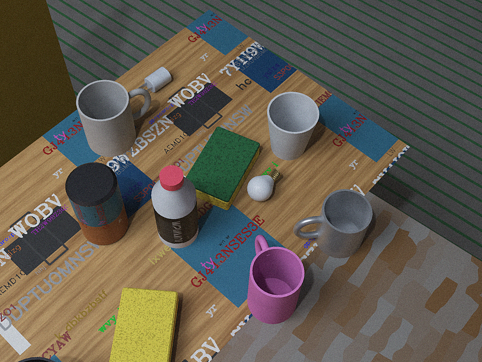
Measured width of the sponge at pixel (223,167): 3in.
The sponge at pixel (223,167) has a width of 3in.
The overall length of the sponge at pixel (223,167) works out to 5in.
